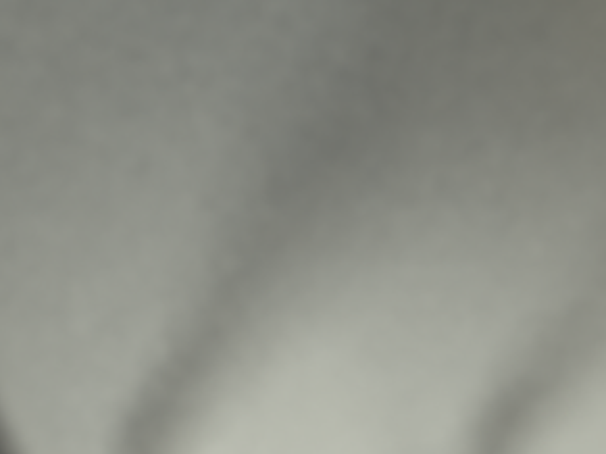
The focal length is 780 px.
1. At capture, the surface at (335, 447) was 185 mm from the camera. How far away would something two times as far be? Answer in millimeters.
370
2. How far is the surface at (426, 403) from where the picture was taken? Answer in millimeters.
189
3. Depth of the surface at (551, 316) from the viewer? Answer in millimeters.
194
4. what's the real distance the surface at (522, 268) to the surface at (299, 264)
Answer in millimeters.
54
